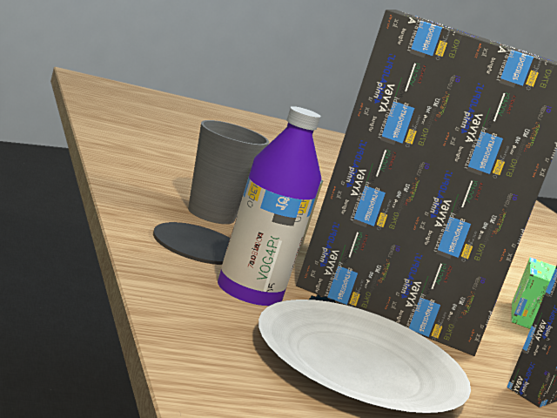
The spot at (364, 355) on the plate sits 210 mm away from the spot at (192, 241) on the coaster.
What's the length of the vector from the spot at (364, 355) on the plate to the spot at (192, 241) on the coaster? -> 210 mm.
